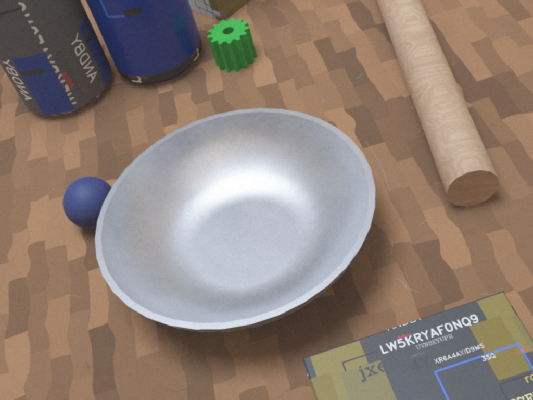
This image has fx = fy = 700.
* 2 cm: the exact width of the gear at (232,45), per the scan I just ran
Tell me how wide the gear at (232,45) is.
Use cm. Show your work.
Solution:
Physical span = 2.0 cm, as given
There's nothing to calculate: the width is 2.0 cm.
